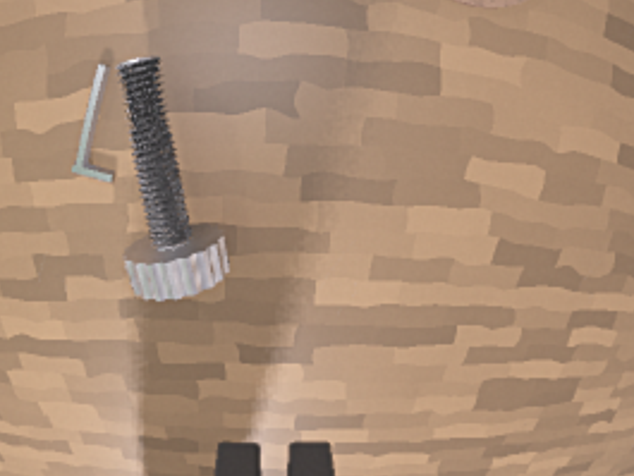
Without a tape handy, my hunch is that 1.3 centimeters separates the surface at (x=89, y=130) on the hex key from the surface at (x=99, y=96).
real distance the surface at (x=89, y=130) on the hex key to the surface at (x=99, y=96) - 1.7 centimeters
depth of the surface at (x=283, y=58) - 18.5 centimeters
